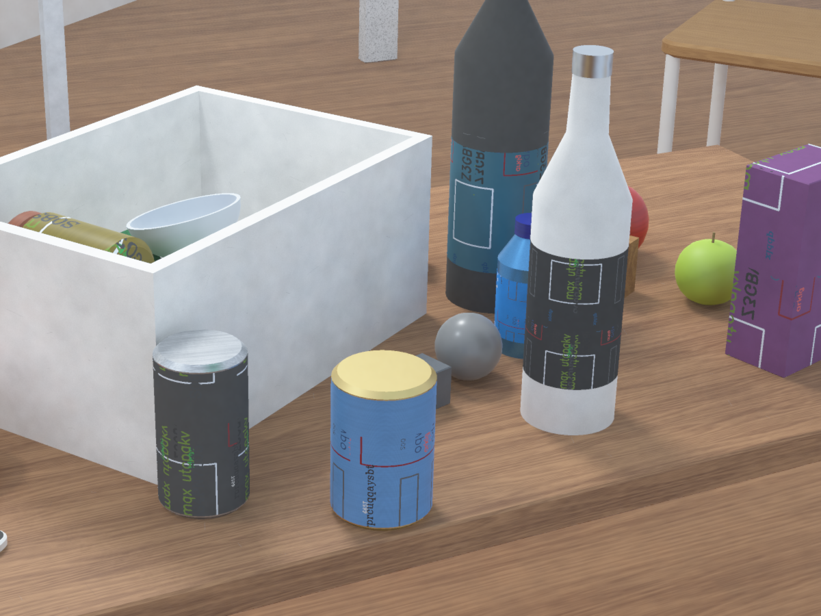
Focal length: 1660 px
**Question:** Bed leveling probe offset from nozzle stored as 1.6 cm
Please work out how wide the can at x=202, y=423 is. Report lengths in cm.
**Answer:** Around 6.5 cm across.

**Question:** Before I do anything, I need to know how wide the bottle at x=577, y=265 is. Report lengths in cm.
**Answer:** I'd put it at 7.4 cm.

